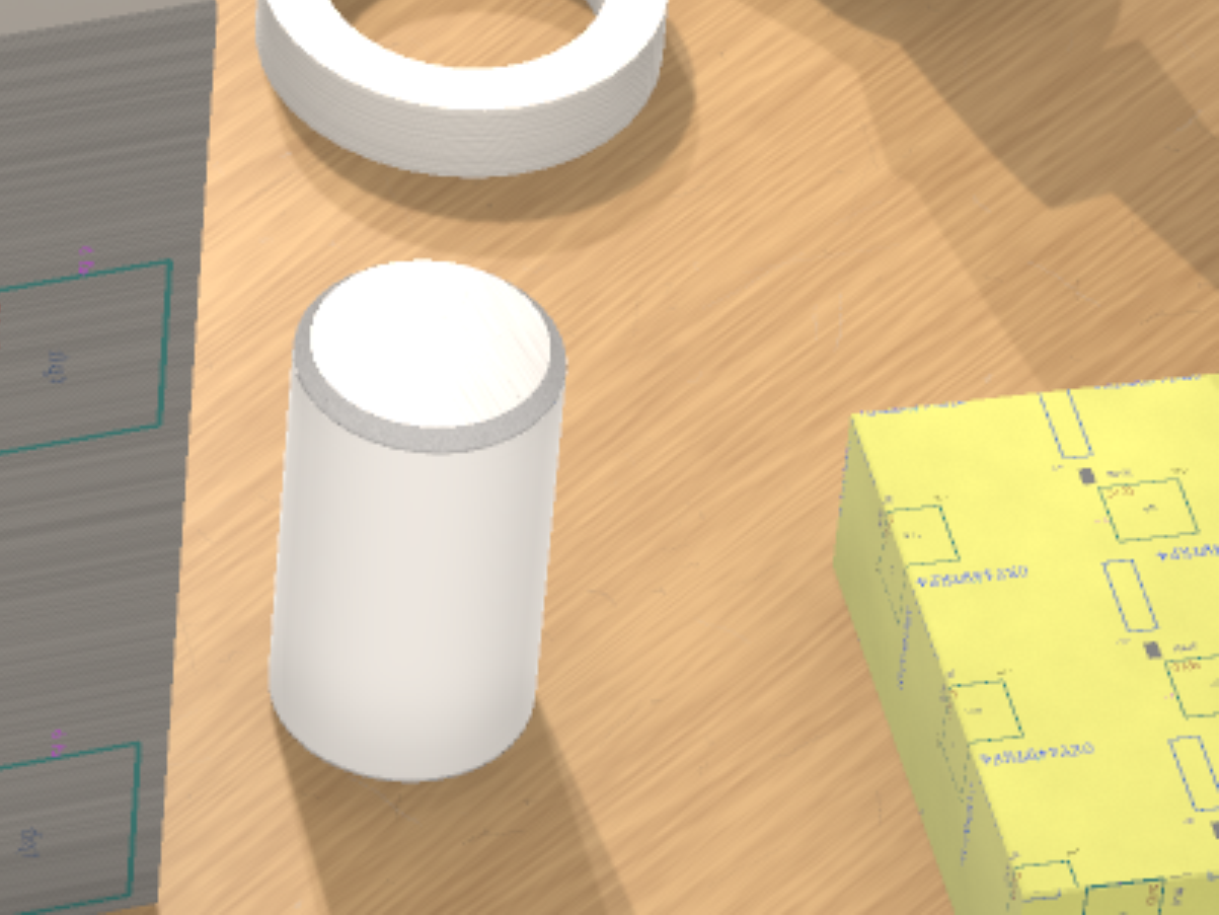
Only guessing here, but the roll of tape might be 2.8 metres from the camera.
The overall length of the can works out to 0.13 metres.
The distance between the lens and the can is 2.79 metres.
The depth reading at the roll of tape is 3 metres.
